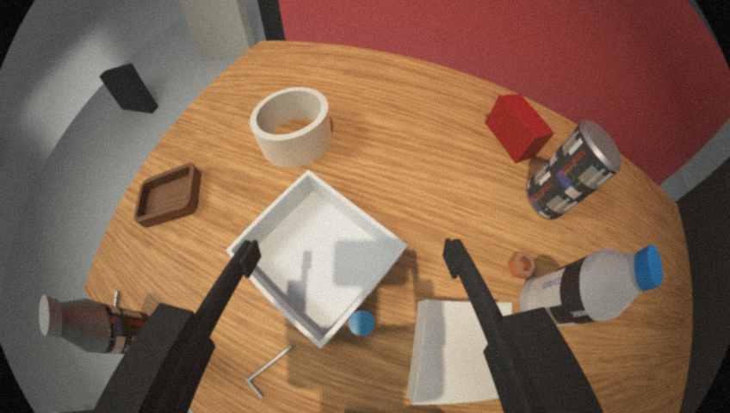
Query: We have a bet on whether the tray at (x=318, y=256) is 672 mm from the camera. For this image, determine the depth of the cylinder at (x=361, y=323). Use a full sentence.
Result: The camera sees the cylinder at (x=361, y=323) at a depth of 167 mm.
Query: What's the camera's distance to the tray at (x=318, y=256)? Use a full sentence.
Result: The scene depth at the tray at (x=318, y=256) is 222 mm.
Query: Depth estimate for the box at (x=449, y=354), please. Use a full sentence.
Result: In camera coordinates, the box at (x=449, y=354) has a depth of 159 mm.
